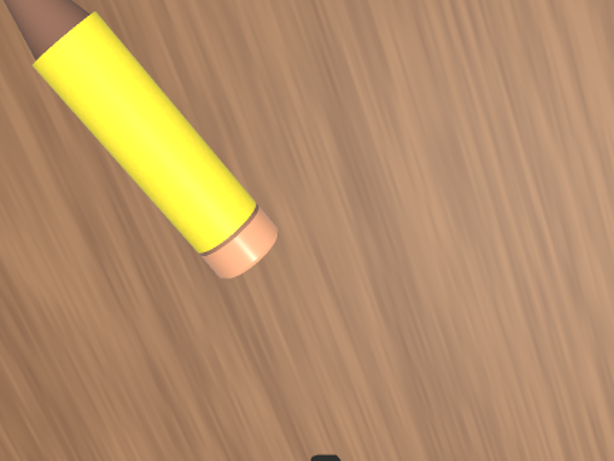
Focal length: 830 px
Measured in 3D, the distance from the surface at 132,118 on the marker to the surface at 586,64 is 0.103 metres.
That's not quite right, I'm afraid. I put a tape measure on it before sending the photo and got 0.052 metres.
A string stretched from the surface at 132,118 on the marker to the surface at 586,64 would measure 0.052 metres.
